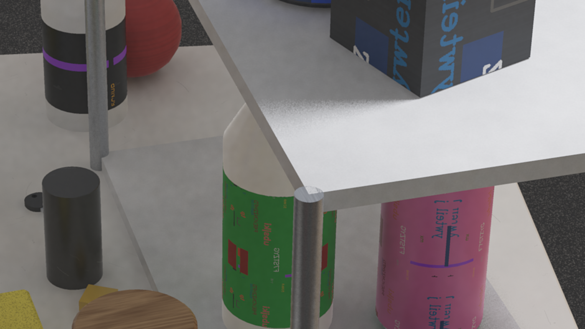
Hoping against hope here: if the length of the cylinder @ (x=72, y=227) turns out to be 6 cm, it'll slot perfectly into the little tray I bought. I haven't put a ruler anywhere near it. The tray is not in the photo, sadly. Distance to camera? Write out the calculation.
Real size ≈ 7.8 cm
Edges: (70, 166), (74, 289)
Apparent size = √((74 − 70)² + (289 − 166)²) = 123 px
Focal length ≈ 2050 px
Depth = focal length × real size ÷ apparent size = 2050 × 7.8 ÷ 123 = 130.0 cm
